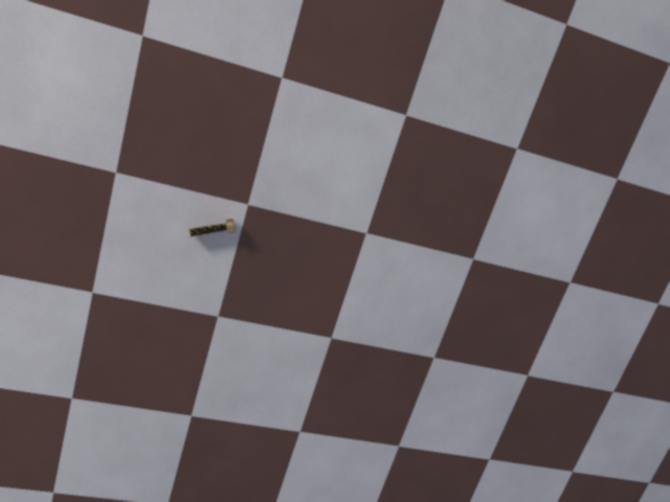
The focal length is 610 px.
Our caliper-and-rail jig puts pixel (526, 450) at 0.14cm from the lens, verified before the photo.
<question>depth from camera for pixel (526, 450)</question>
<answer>0.14cm can't be right. It looks like about 34.7cm.</answer>
